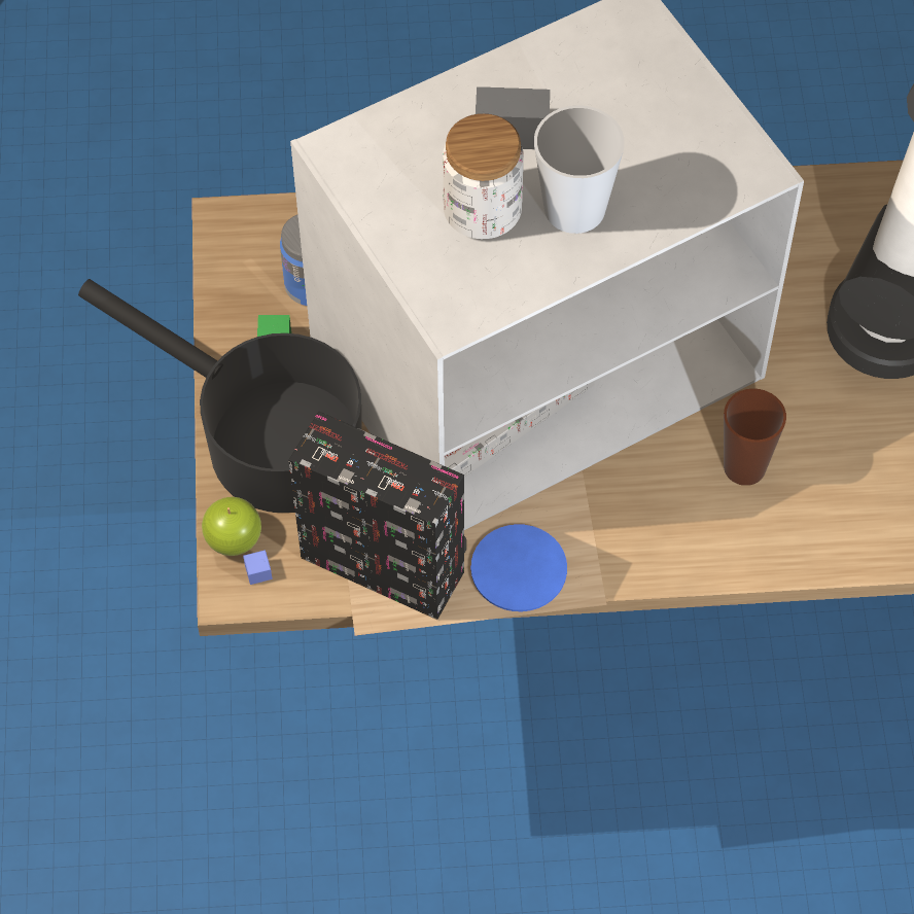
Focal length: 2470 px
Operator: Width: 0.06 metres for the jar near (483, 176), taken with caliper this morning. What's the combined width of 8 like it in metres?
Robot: 0.48 metres
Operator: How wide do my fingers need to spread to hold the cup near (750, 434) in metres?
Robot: 0.05 metres
